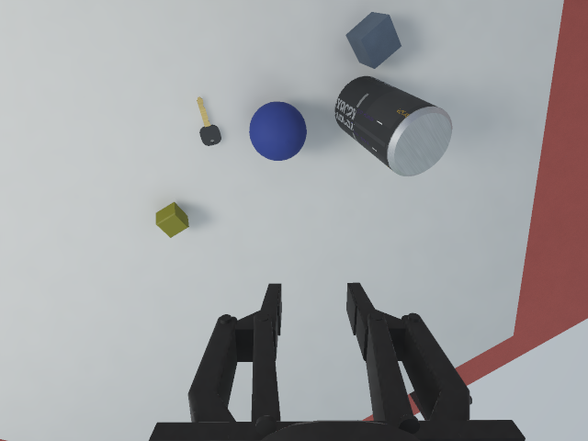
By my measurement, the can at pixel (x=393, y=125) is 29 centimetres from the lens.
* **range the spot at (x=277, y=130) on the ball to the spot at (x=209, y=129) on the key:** 8 centimetres
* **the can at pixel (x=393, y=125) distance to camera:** 29 centimetres
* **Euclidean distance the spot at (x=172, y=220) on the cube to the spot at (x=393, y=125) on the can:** 26 centimetres
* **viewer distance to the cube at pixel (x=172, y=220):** 38 centimetres
